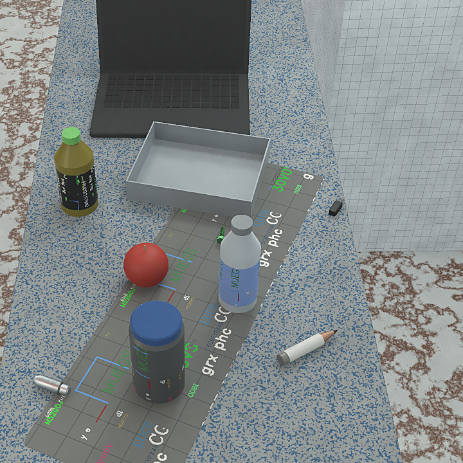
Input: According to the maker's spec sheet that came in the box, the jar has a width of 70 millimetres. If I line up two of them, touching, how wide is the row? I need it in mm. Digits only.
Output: 140
